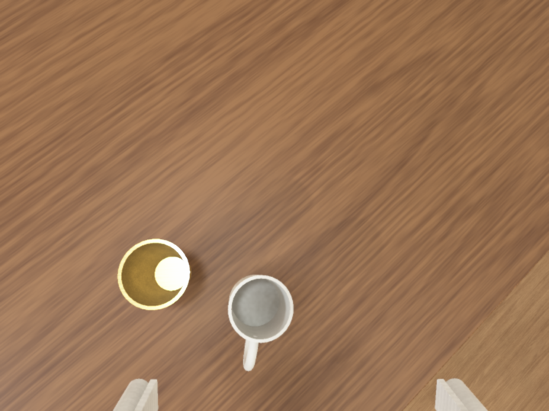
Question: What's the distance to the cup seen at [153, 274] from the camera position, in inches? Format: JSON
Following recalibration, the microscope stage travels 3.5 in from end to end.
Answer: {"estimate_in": 17.9}

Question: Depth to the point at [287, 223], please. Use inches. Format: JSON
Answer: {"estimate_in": 19.5}

